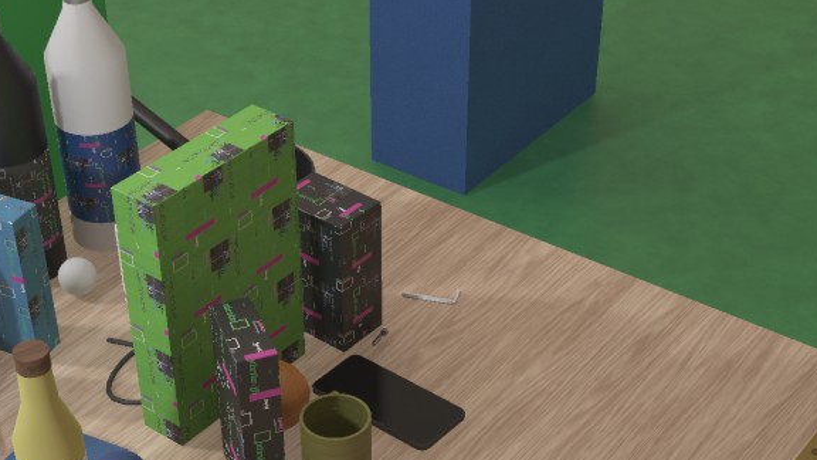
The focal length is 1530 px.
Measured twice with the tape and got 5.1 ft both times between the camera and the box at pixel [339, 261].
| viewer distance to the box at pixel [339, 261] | 5.1 ft |
